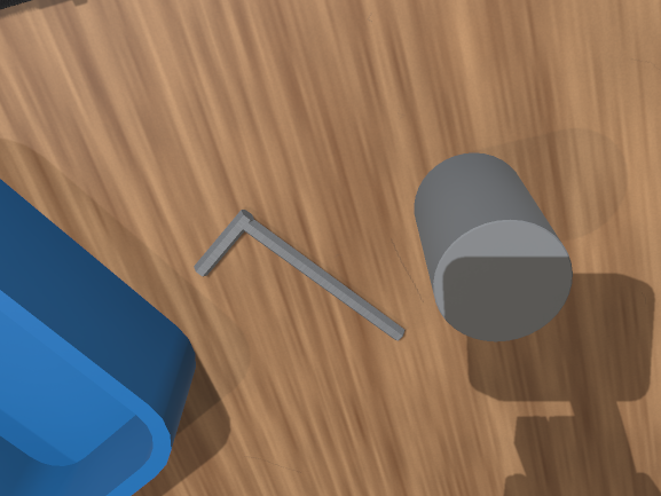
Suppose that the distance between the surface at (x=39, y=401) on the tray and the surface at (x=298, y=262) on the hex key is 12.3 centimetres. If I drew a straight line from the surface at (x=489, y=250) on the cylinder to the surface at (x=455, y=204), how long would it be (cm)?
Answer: 2.2 centimetres
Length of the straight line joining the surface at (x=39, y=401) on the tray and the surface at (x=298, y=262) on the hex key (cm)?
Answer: 12.3 centimetres
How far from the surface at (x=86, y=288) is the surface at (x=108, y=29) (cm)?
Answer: 8.7 centimetres
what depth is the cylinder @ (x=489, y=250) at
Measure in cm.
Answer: 20.1 centimetres
